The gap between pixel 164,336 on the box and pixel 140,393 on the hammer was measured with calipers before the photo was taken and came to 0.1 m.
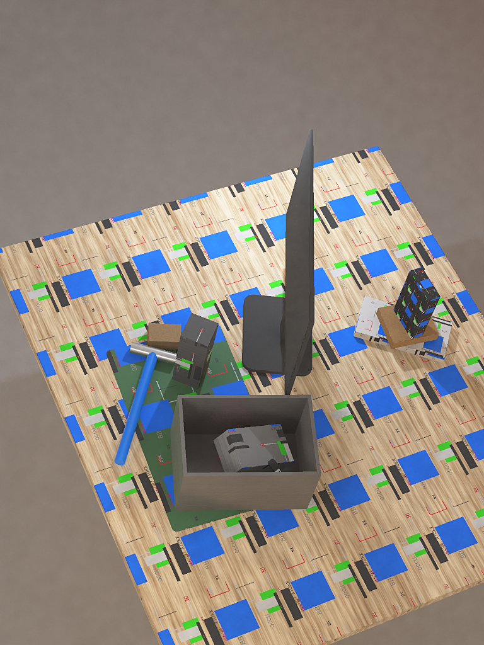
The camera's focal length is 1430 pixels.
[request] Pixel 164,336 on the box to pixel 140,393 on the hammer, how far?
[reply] 0.1 m
